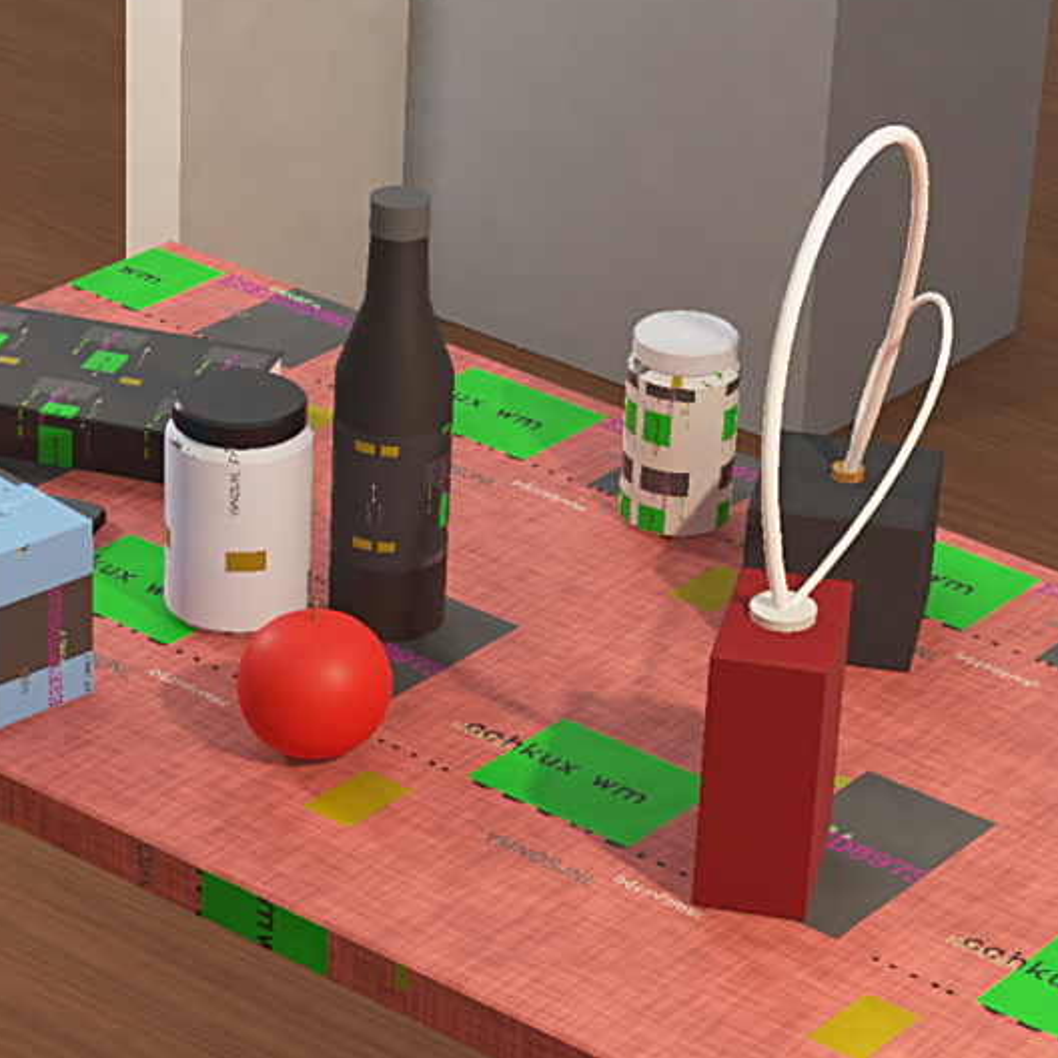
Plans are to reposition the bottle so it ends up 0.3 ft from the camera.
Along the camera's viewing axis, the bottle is 6.7 ft out.
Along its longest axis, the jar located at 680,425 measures 0.4 ft.
